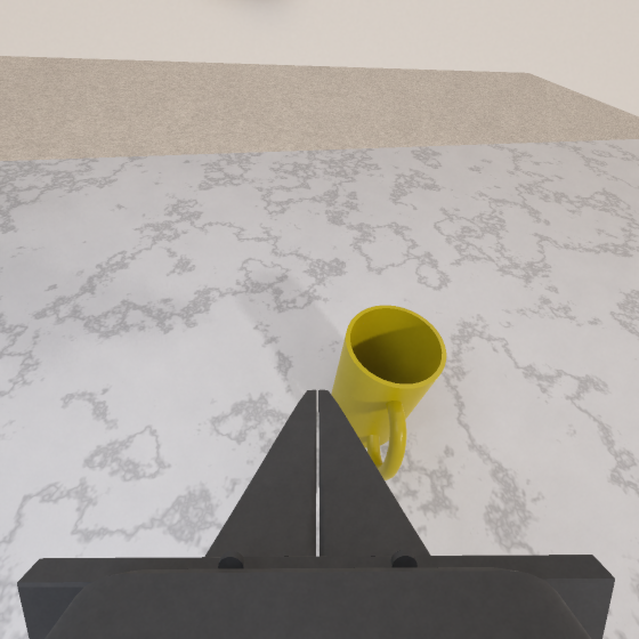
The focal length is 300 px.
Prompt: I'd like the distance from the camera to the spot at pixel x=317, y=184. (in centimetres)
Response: 55.7

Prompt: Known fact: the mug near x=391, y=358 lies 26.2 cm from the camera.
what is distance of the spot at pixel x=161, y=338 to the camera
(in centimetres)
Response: 32

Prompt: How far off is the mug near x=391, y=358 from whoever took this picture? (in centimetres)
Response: 26.2

